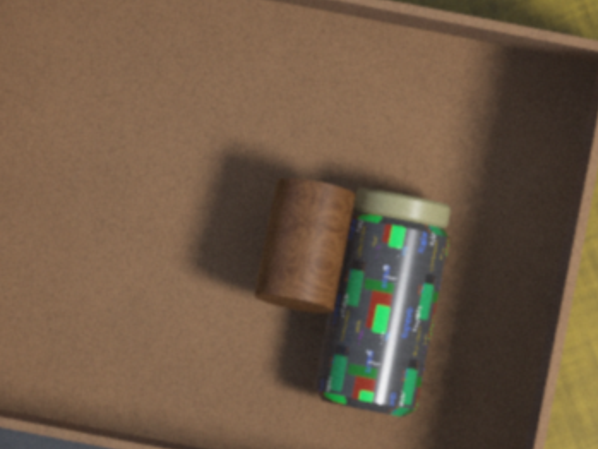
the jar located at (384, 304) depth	260cm
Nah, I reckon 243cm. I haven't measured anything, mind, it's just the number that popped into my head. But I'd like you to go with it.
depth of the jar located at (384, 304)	260cm
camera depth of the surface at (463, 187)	267cm
